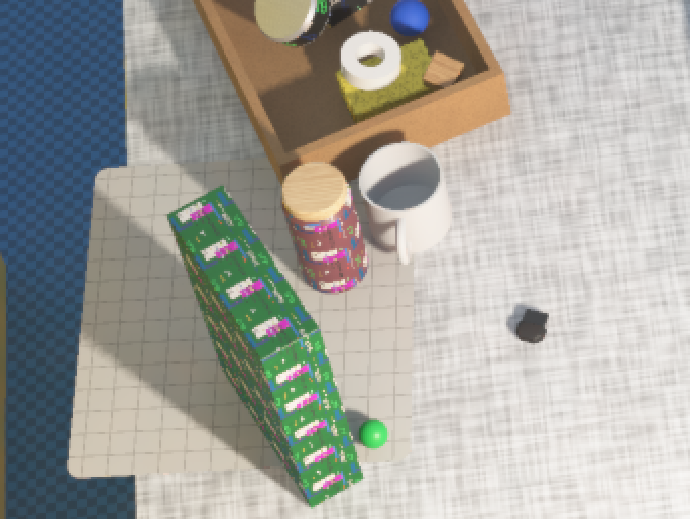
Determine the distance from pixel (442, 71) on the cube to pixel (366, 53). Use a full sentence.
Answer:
A string stretched from pixel (442, 71) on the cube to pixel (366, 53) would measure 0.1 m.
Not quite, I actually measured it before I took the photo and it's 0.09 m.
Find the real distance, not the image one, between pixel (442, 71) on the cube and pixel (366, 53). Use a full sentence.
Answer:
The direct distance between pixel (442, 71) on the cube and pixel (366, 53) works out to 0.09 m.
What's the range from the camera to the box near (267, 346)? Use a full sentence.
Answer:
Relative to the camera, the box near (267, 346) sits at a depth of 2.28 m.
